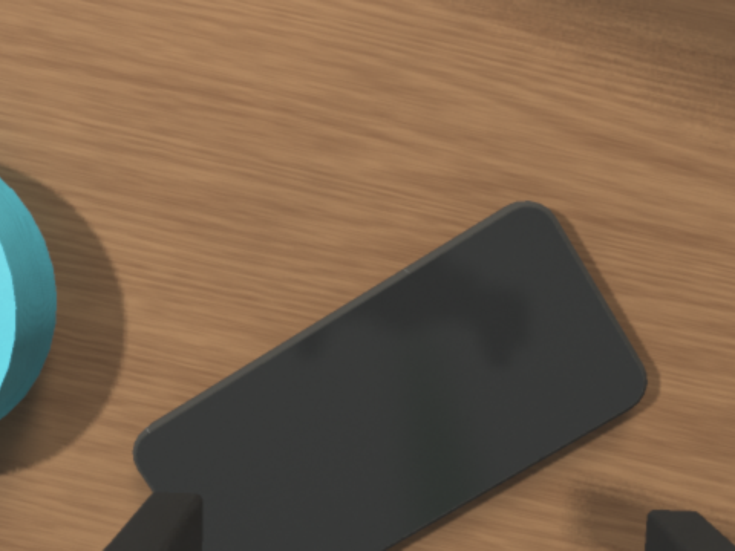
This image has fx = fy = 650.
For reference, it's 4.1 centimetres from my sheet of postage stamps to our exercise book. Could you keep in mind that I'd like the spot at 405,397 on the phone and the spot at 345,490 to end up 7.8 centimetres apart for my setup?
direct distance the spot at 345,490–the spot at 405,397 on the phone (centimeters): 3.7
